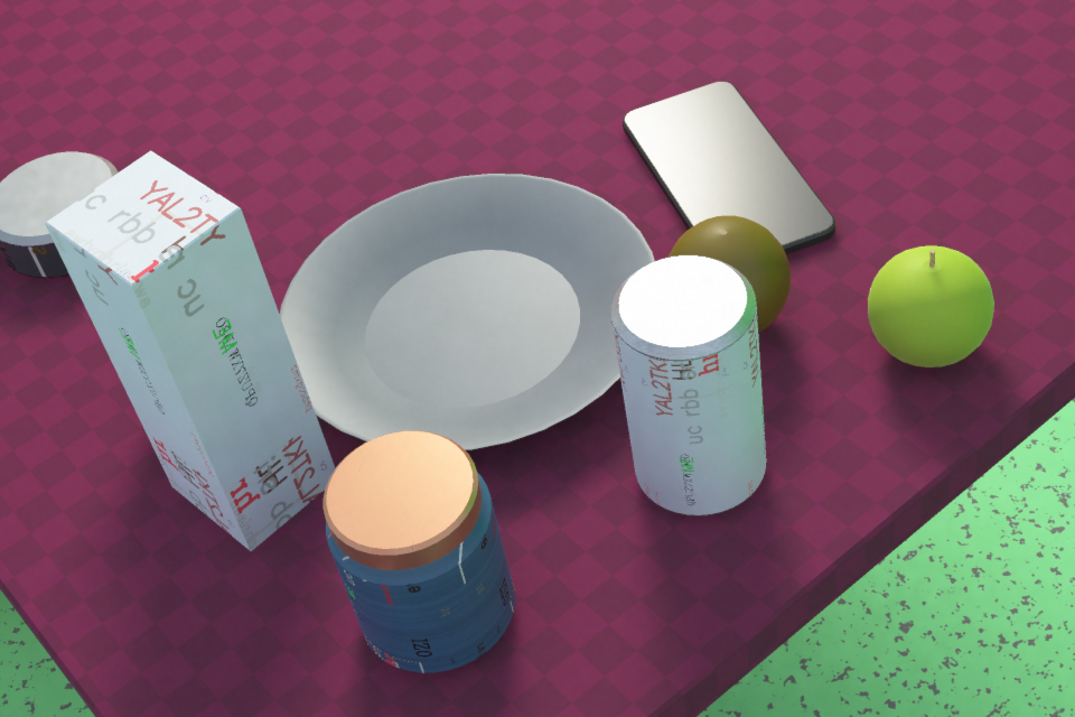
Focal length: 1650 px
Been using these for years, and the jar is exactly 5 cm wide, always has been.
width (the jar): 5 cm
